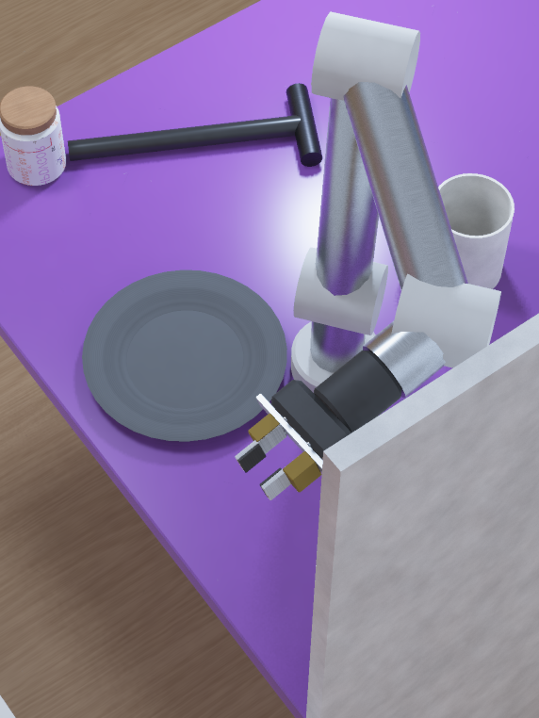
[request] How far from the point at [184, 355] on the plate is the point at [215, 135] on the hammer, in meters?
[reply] 0.3 meters
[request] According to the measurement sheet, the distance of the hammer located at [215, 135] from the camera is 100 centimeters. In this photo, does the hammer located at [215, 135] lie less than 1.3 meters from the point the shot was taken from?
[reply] Yes
